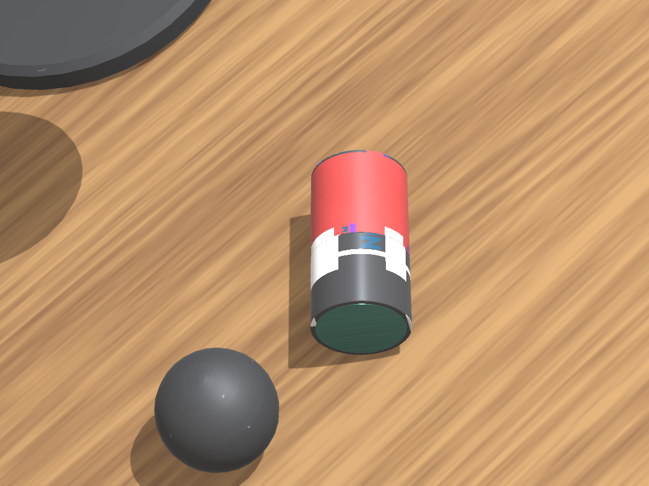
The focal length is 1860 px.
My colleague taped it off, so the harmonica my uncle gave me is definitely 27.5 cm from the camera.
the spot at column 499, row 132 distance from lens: 65.8 cm
